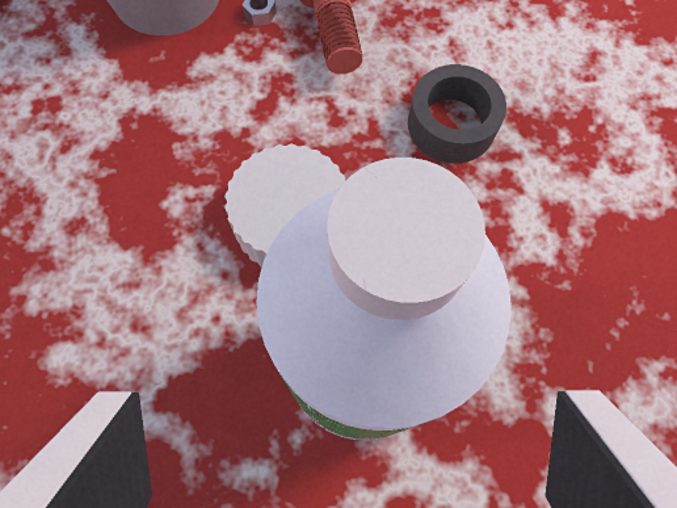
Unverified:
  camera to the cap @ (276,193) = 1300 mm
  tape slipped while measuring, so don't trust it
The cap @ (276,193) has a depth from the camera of 247 mm.
